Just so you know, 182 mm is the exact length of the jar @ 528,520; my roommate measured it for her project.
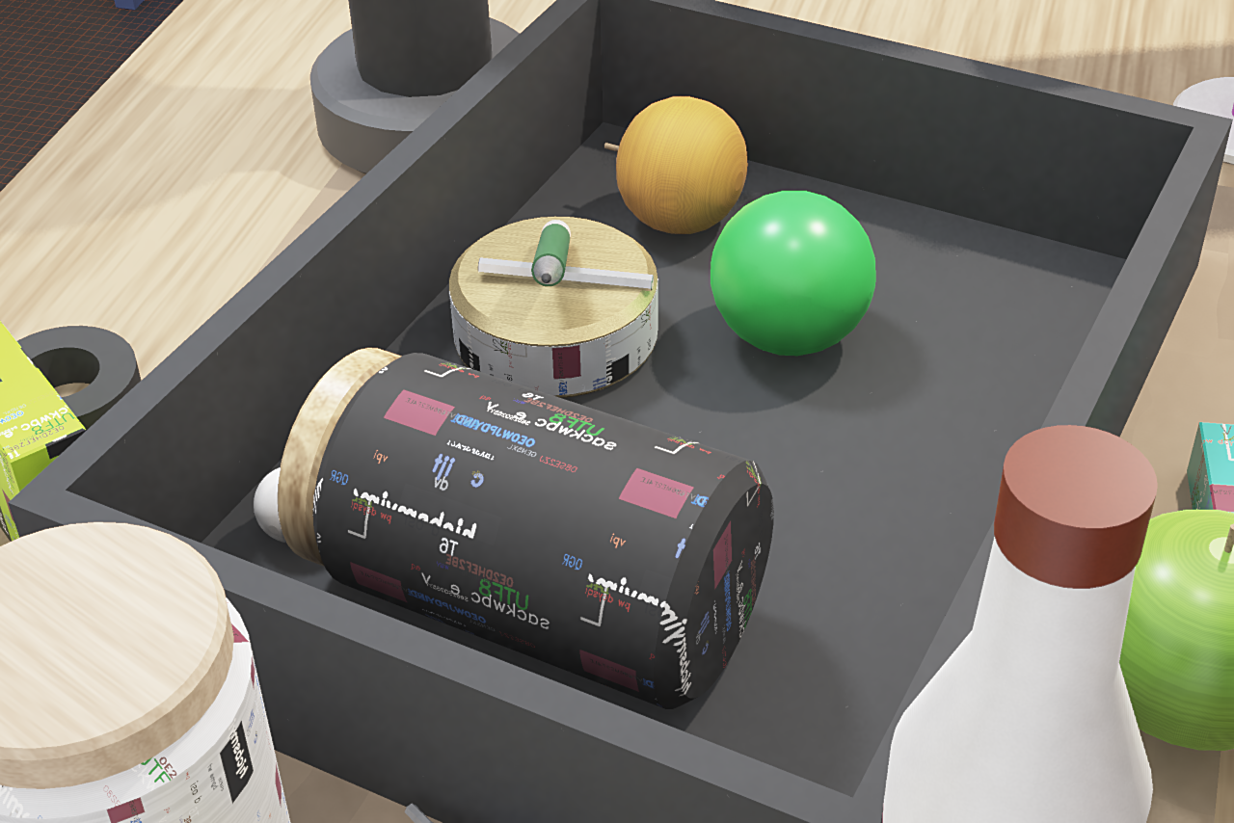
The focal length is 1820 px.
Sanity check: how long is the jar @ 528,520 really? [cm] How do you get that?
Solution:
Physical size ≈ 18.2 cm (your figure)
Answer: 18.2 cm
